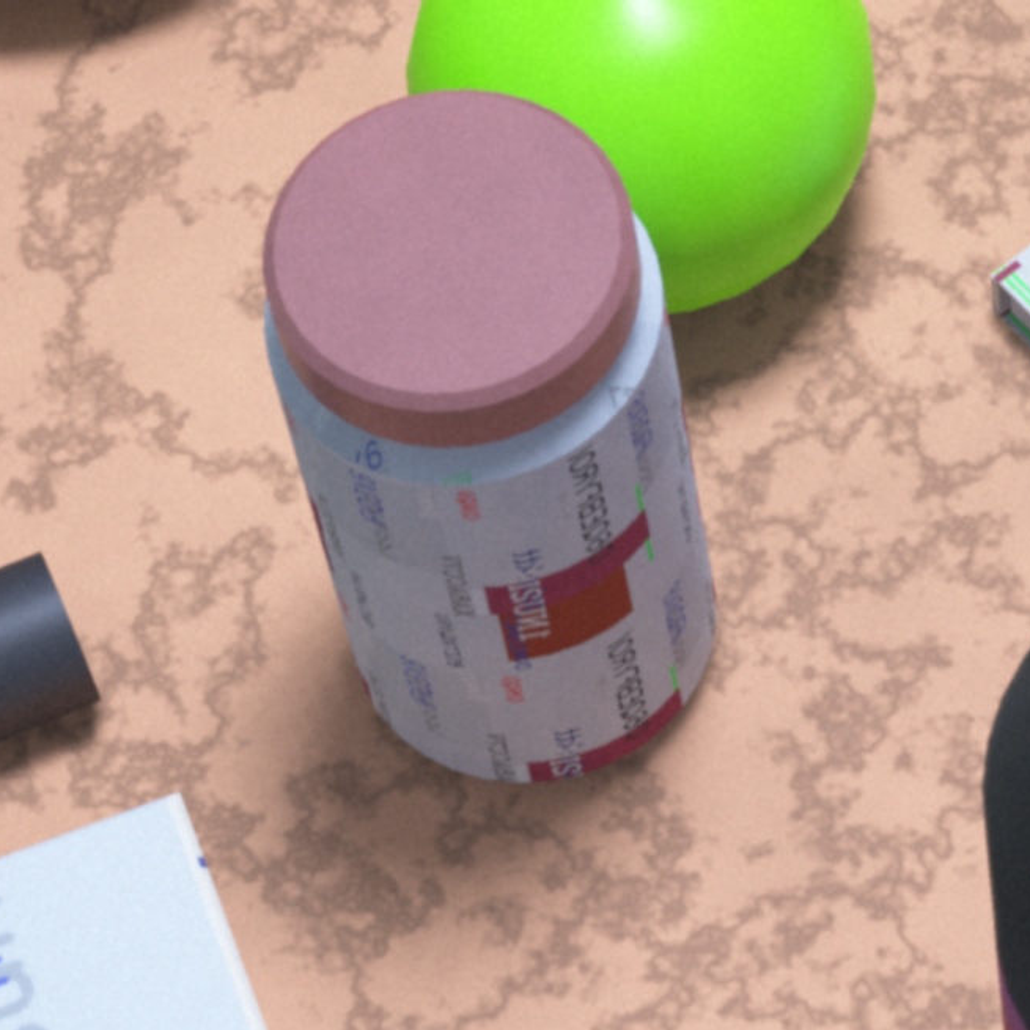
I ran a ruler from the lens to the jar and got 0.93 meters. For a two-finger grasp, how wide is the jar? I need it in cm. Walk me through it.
Distance = 93.0 cm, as given
Opposite edges: (301, 469), (681, 402)
Size in pixels = √((681 − 301)² + (469 − 402)²) = 386 px
Focal length ≈ 6080 px
Real size = distance × size in pixels / focal length = 93.0 × 386 / 6080 = 5.9 cm
